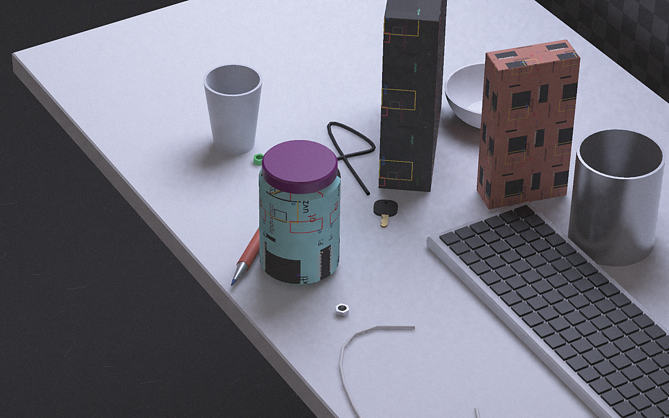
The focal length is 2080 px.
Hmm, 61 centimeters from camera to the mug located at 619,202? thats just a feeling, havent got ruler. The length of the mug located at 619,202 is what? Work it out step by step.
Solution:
Distance from the camera ≈ 217.9 cm
Edges: (608, 265), (623, 128)
Apparent span = √((623 − 608)² + (265 − 128)²) = 138 px
Actual span = distance from the camera × apparent span / focal length = 217.9 × 138 / 2080 = 14.5 cm
